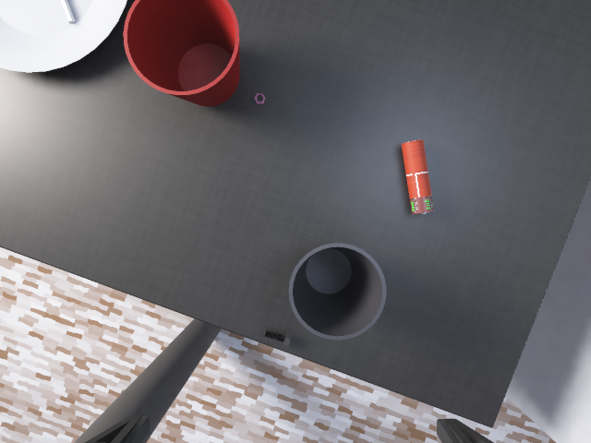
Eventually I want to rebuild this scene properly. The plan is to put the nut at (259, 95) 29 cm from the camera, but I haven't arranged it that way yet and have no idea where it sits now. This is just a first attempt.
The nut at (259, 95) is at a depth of 41.1 cm.
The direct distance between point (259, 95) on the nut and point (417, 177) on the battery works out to 17.6 cm.
